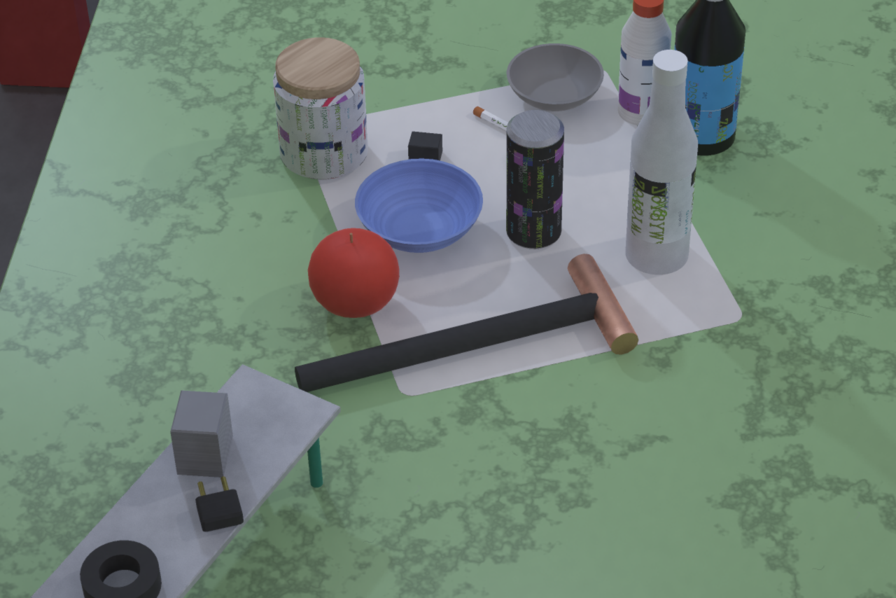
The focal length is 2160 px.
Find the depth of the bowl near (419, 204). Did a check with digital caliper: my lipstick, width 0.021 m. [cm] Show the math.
True size ~ 12.1 cm
Edge pixels: (355, 205), (481, 205)
Size in the image = 481 - 355 = 126 px
Distance from the camera = focal length * true size / size in the image = 2160 * 12.1 / 126 = 207.4 cm
